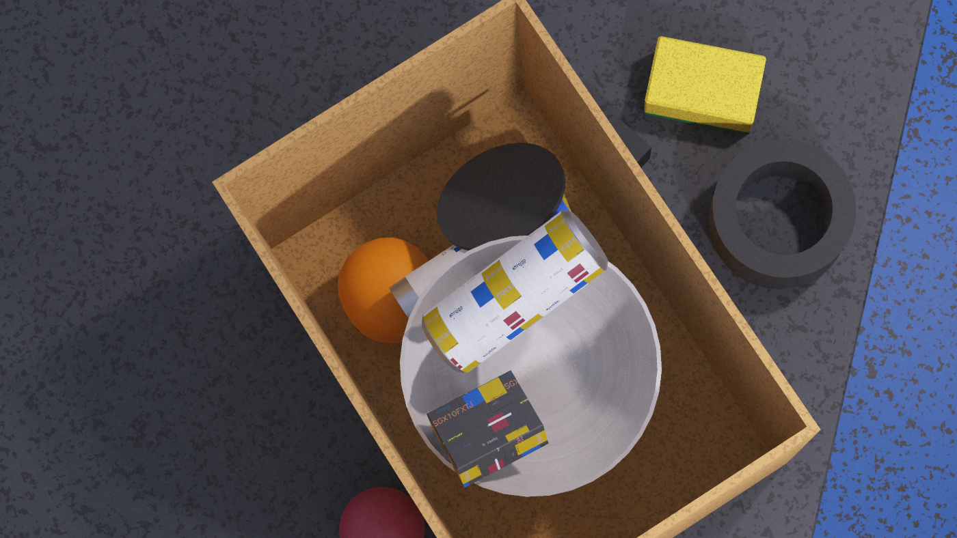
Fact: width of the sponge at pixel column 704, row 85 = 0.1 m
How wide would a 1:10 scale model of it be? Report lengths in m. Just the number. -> 0.01
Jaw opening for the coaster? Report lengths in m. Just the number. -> 0.12
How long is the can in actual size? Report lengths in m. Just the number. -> 0.16
